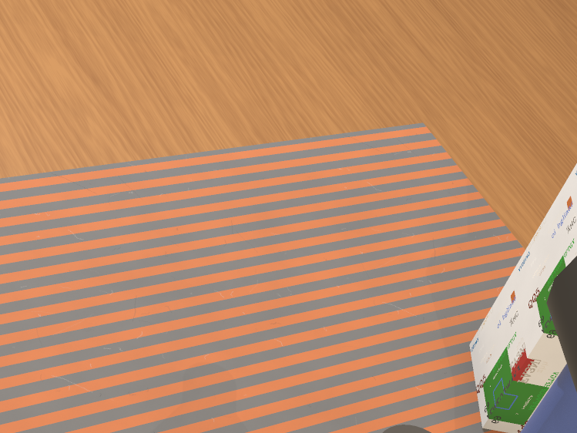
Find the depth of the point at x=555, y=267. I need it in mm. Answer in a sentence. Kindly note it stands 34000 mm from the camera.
About 864 mm, going by the photo. Is 34000 mm a typo?

